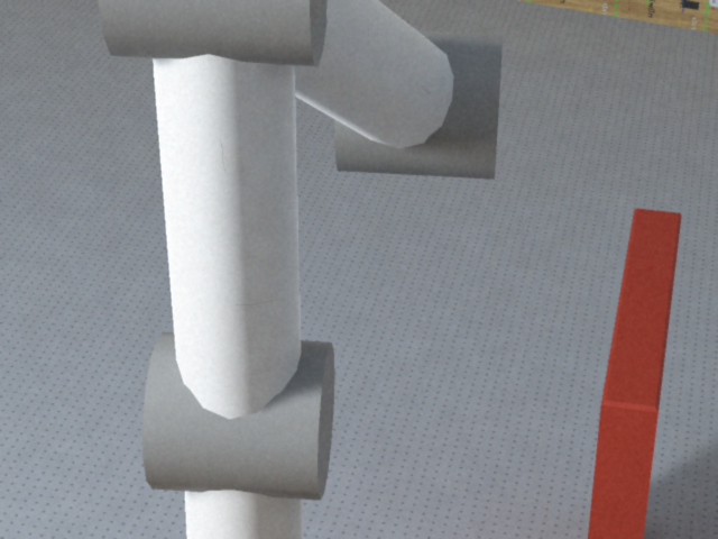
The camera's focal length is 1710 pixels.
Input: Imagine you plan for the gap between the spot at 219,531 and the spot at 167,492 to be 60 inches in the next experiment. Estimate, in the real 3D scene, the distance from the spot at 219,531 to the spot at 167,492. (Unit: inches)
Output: 62.2 inches
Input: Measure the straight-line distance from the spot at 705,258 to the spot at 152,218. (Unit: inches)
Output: 39.3 inches
